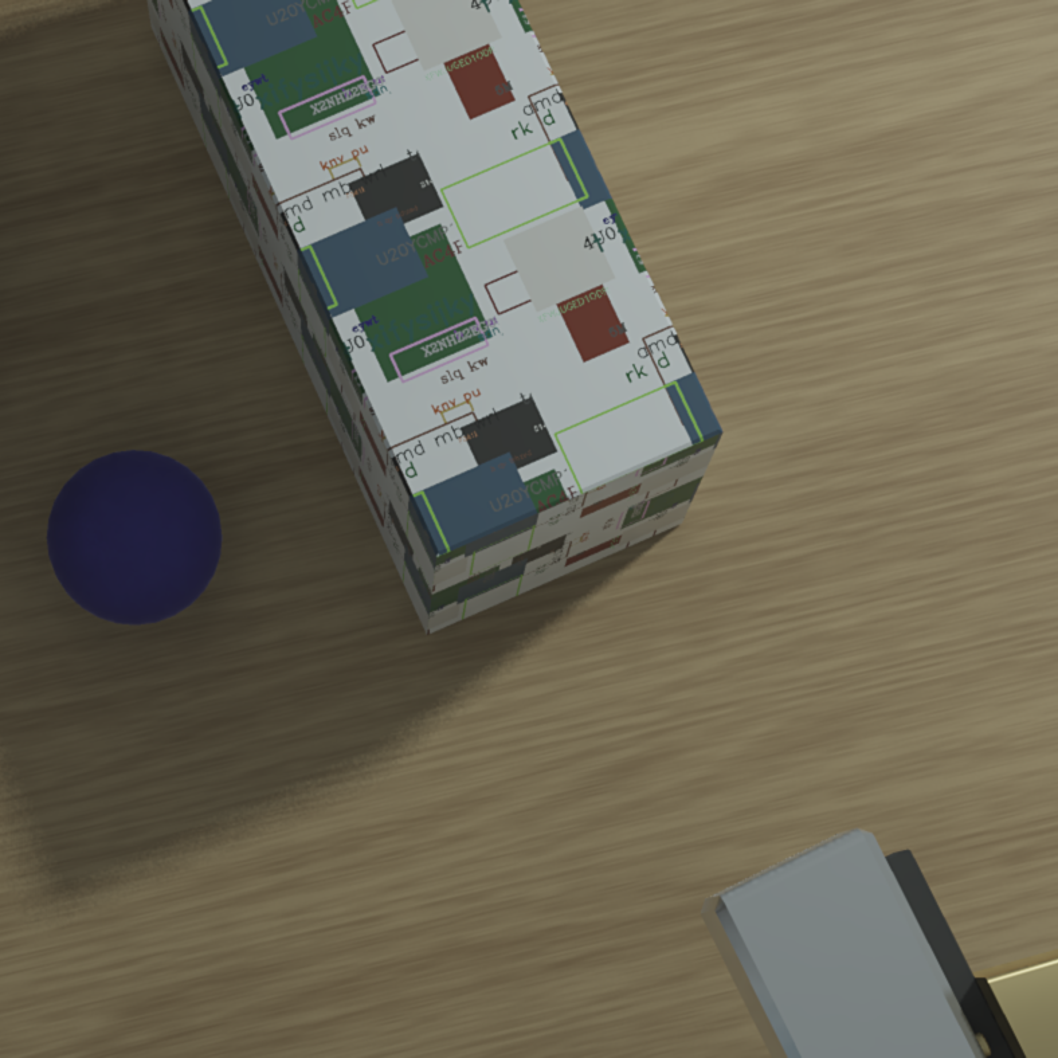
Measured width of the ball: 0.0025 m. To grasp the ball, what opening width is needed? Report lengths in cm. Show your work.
0.0025 m can't be right, so I'll go by the picture.
Depth ~ 83.5 cm
Opposite edges: (54, 567), (215, 507)
Size in pixels = sqrt((215 - 54)**2 + (567 - 507)**2) = 172 px
Focal length ~ 3720 px
Real size = depth * size in pixels / focal length = 83.5 * 172 / 3720 = 3.9 cm
